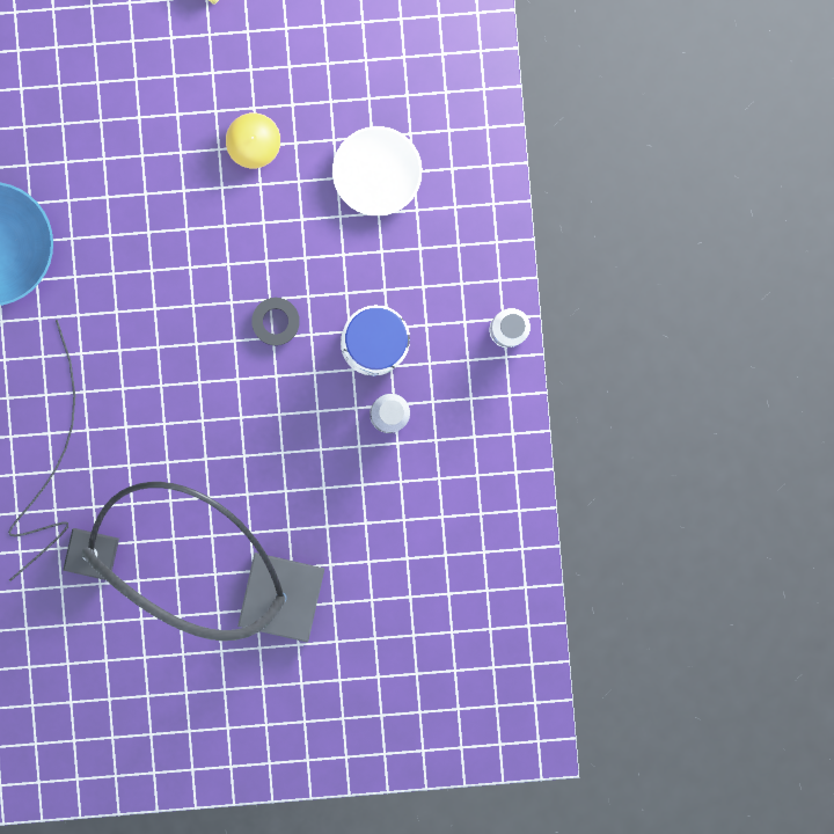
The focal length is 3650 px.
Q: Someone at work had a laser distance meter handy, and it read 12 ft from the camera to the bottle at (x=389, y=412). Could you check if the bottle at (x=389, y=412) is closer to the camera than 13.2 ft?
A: Yes
